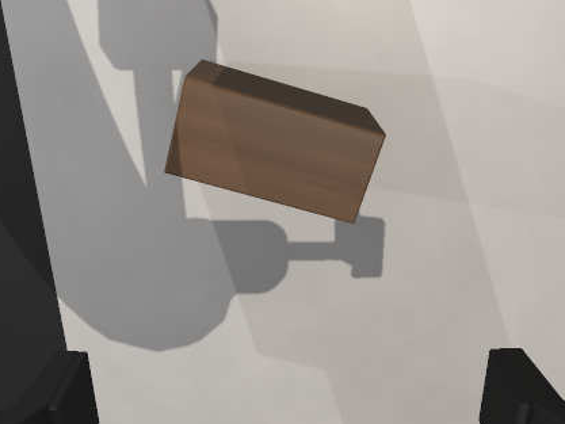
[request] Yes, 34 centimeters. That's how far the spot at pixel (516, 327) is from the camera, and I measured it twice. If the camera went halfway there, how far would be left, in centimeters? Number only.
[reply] 17
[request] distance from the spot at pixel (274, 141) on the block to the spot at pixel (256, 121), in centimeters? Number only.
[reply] 1.1
